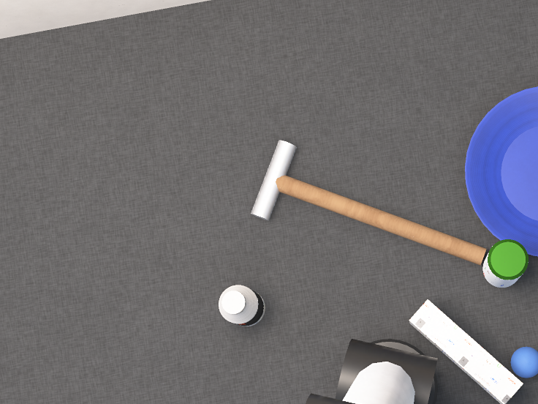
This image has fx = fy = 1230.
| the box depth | 1.63 m |
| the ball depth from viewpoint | 1.67 m |
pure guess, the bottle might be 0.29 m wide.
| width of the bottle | 0.05 m |
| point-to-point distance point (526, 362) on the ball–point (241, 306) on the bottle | 0.39 m |
